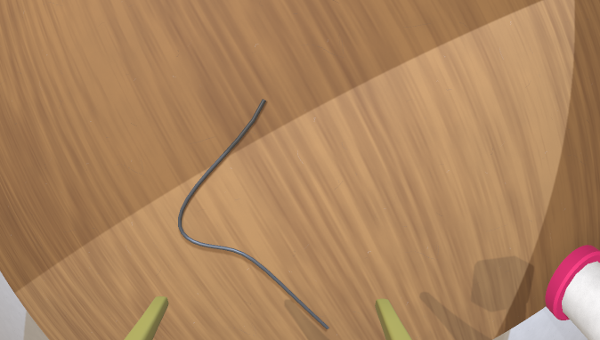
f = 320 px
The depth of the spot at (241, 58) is 21.9cm.
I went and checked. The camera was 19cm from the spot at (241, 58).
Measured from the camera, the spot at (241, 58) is 19cm away.
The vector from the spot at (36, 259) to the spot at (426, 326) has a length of 37.9cm.
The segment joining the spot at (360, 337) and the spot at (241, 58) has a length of 23.2cm.
